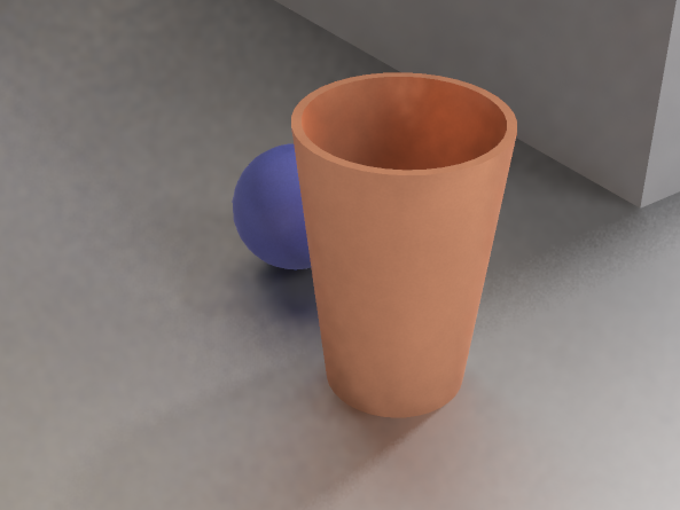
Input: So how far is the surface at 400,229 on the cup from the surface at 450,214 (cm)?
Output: Straight line: 1.4 centimeters.
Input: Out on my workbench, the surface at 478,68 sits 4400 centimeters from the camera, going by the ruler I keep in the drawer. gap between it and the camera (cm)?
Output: I think there's been a mix-up: it looks like 53.5 centimeters, not 4400 centimeters.
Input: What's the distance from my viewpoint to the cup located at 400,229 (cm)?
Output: It's about 31.7 centimeters away.
